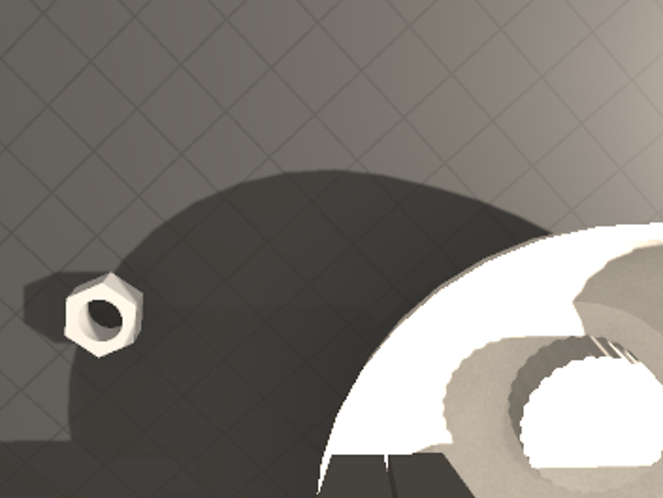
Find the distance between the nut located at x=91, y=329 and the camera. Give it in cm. 19 cm.
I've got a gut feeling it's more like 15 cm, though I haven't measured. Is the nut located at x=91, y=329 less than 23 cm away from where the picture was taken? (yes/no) Yes.
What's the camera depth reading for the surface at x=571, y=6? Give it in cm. 18 cm.
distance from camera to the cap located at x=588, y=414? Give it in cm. 19 cm.
